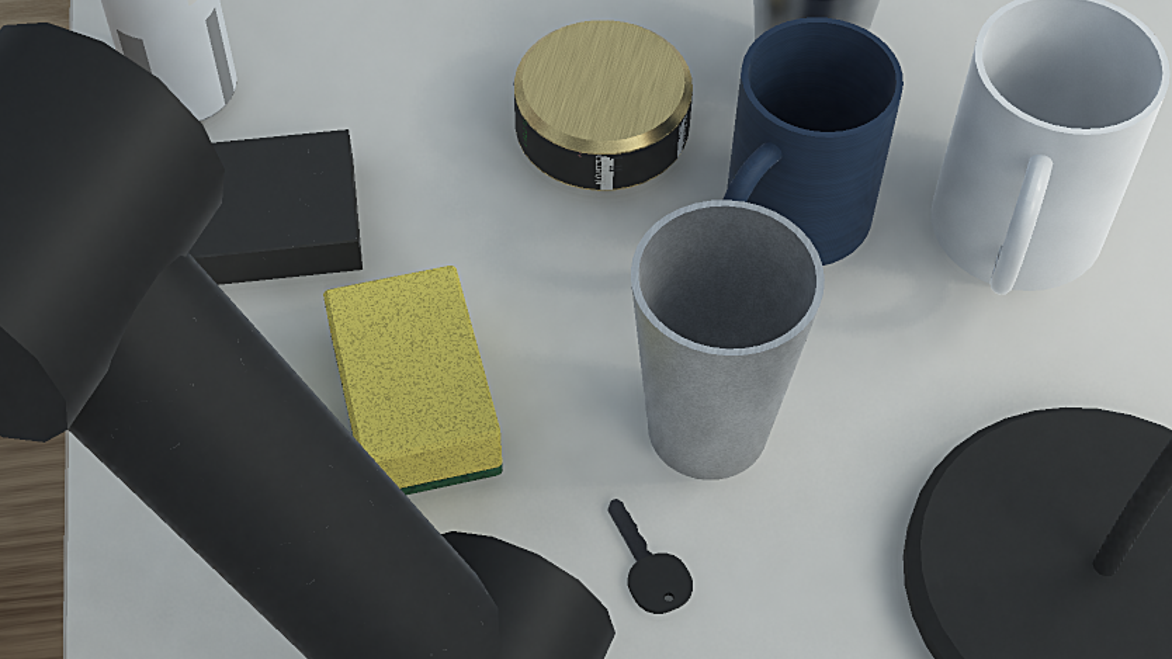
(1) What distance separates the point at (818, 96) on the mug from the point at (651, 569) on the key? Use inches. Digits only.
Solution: 9.6
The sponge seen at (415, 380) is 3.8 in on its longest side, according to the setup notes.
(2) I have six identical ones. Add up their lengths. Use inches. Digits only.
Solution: 22.8
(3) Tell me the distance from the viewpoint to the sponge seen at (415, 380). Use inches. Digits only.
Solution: 29.8
